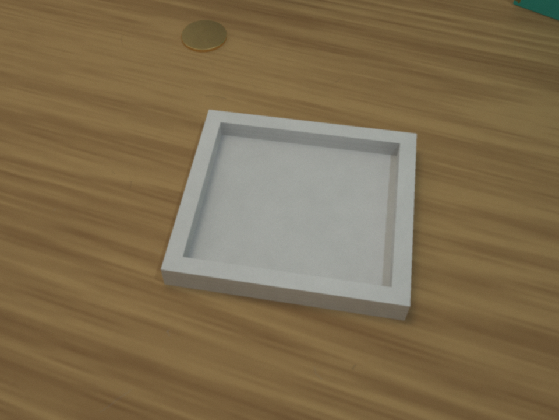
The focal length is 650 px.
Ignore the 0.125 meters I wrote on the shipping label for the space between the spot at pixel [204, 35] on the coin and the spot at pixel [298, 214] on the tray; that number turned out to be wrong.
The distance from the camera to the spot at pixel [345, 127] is 0.284 meters.
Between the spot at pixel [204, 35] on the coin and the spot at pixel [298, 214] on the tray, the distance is 0.123 meters.
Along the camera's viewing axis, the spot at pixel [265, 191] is 0.273 meters out.
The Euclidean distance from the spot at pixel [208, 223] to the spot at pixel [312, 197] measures 0.045 meters.
